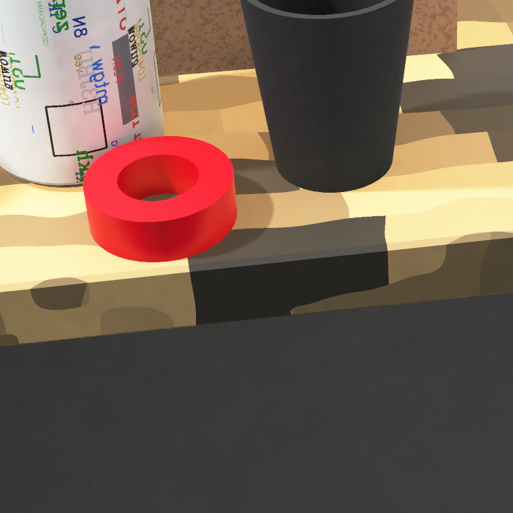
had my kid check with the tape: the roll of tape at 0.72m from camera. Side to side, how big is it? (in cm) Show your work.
Depth = 72.0 cm (your figure)
Opposite edges: (86, 206), (235, 192)
Apparent size = √((235 - 86)² + (206 - 192)²) = 150 px
Focal length ≈ 1580 px
True size = depth · apparent size / focal length = 72.0 · 150 / 1580 = 6.8 cm
